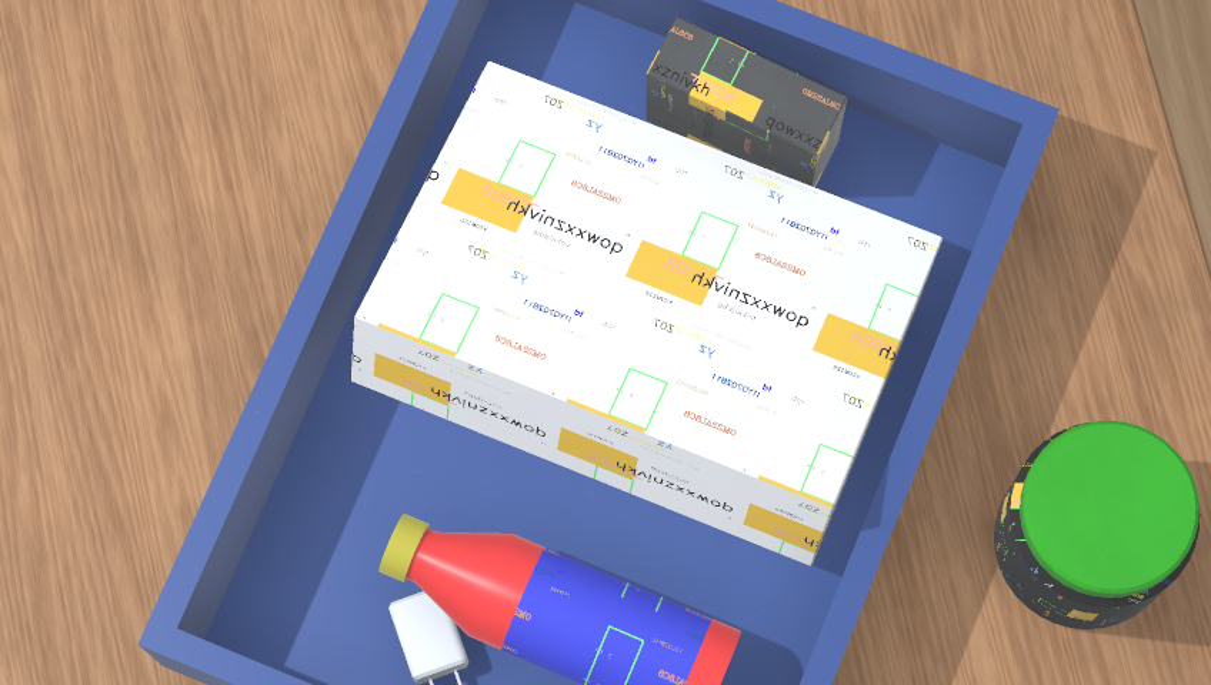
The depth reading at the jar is 1.37 metres.
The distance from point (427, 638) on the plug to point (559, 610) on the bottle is 0.07 metres.
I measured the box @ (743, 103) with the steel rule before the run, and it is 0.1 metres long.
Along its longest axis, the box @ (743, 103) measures 0.1 metres.
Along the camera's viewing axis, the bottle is 1.43 metres out.
